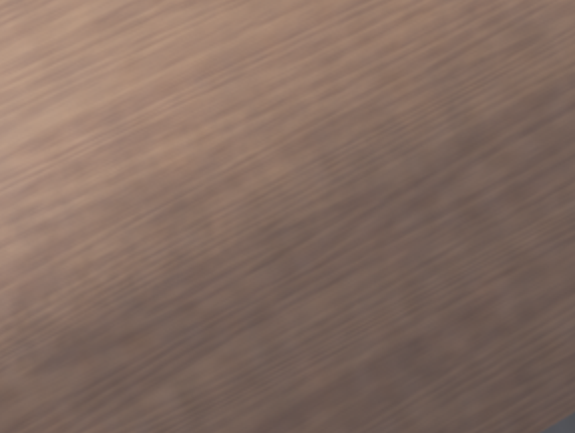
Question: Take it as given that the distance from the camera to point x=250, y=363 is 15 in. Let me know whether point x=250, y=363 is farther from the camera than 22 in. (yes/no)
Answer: no

